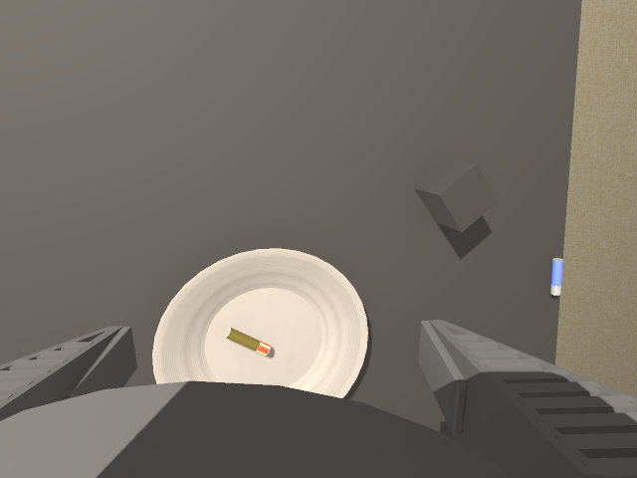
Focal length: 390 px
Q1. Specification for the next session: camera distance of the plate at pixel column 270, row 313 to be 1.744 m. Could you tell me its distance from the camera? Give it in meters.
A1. 0.375 m

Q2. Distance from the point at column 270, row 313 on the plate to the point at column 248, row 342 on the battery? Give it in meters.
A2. 0.033 m

